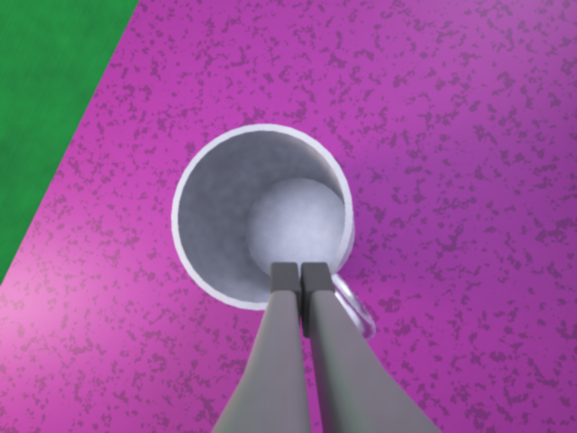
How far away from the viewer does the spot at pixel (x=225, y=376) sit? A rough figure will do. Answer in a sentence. It's 27 centimeters away.
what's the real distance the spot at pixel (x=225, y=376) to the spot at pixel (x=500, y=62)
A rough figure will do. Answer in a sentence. It comes to 29 centimeters.
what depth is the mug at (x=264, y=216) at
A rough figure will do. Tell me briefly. About 27 centimeters.
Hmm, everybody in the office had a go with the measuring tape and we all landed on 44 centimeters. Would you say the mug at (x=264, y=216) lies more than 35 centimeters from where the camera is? Yes.
